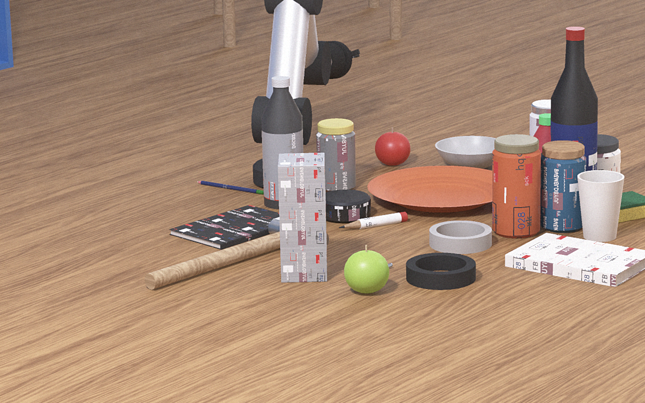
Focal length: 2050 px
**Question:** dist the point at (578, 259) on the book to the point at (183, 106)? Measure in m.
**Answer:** 1.27 meters.

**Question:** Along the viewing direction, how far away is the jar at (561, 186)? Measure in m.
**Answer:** 3.22 meters.

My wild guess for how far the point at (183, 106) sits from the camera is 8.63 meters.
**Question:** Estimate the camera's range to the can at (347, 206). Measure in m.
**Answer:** 3.31 meters.

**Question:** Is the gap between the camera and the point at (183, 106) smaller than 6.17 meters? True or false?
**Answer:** True.

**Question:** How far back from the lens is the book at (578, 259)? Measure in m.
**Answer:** 3.06 meters.

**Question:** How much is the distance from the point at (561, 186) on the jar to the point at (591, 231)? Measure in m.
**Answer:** 0.09 meters.

